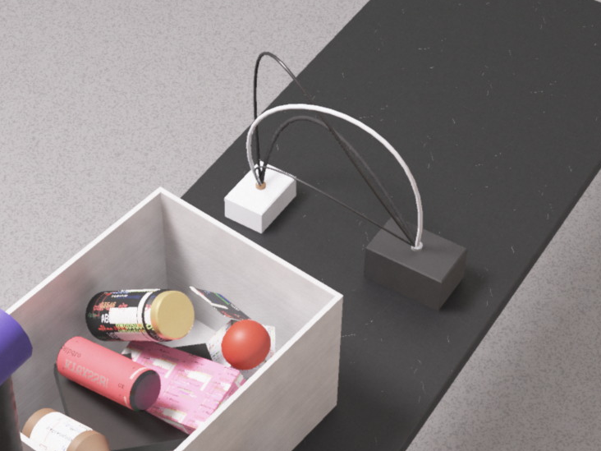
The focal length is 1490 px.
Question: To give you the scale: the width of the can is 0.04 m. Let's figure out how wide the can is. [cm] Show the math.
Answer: True span ≈ 4.0 cm, as given
So the width is 4.0 cm.
